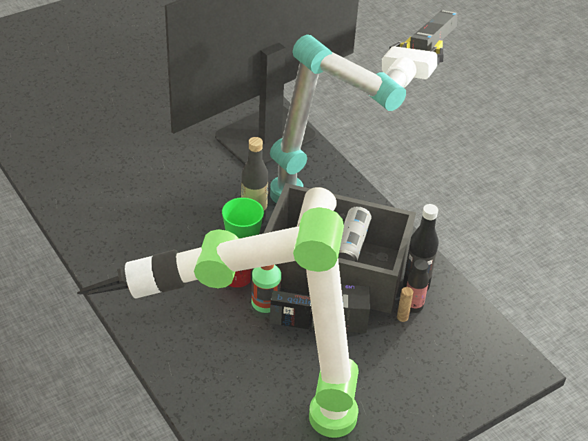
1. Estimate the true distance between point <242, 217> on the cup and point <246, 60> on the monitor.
around 0.37 m
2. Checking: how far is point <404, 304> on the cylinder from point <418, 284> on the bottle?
around 0.05 m
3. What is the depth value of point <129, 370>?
around 3.1 m
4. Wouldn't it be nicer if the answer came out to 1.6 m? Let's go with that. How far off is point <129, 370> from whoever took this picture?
around 3.1 m
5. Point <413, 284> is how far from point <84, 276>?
around 0.72 m
